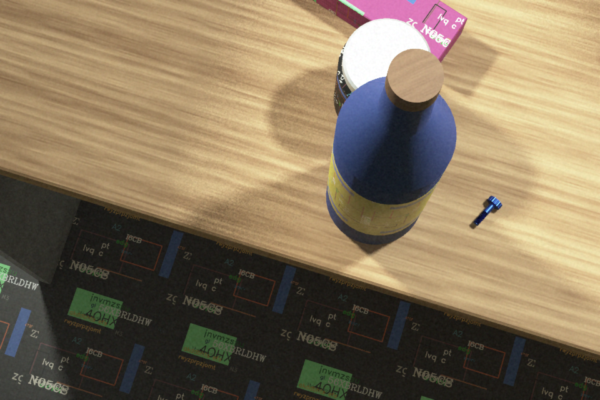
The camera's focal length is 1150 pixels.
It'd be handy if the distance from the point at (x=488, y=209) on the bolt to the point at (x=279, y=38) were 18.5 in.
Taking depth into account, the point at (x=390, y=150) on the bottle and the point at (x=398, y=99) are 2.9 in apart.
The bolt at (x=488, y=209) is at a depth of 35.1 in.
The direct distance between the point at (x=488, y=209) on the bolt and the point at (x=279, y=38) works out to 8.5 in.
